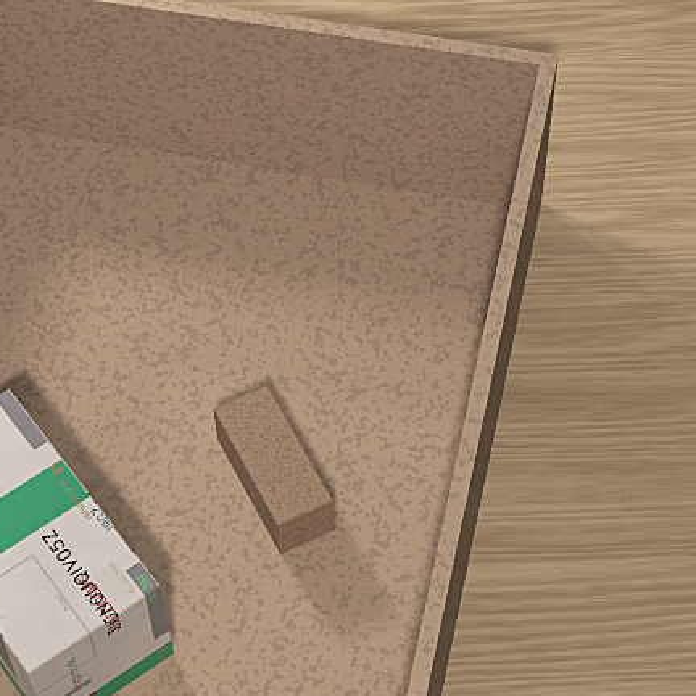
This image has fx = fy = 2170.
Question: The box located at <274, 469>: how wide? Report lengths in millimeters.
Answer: 33

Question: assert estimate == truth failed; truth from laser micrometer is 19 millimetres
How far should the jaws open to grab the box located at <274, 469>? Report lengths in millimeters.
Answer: 19

